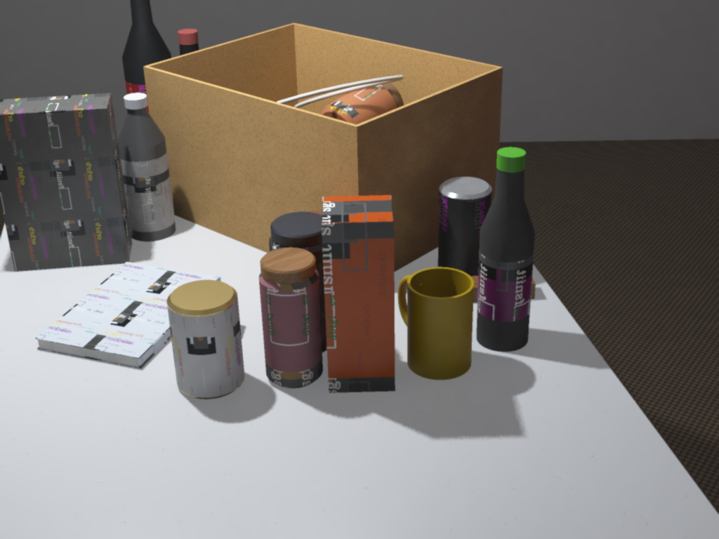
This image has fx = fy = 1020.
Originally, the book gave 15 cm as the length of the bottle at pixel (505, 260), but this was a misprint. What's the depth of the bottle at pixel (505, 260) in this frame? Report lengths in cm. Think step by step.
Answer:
Physical span ~ 23.5 cm
Opposite edges: (500, 351), (512, 147)
Span in pixels = sqrt((512 - 500)**2 + (351 - 147)**2) = 204 px
Depth = focal length * physical span / span in pixels = 1020 * 23.5 / 204 = 117.5 cm
